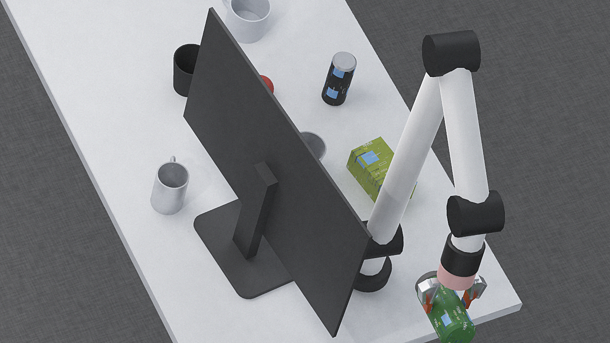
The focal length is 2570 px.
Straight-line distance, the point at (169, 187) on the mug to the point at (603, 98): 1.87 m.
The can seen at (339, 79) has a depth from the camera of 5.45 m.
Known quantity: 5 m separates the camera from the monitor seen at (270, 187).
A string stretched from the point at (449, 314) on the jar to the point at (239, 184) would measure 0.61 m.
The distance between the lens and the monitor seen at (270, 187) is 5 m.
